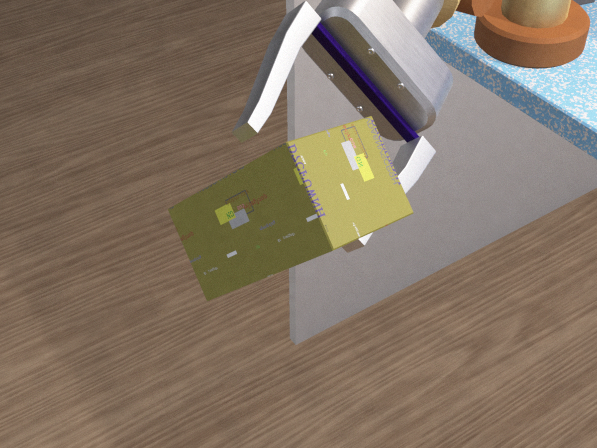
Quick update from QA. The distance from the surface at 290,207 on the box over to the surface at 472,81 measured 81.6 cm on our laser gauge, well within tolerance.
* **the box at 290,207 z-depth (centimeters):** 37.9
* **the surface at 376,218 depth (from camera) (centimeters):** 39.3
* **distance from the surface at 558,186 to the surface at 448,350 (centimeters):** 37.5
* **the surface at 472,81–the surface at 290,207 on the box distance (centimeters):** 81.6
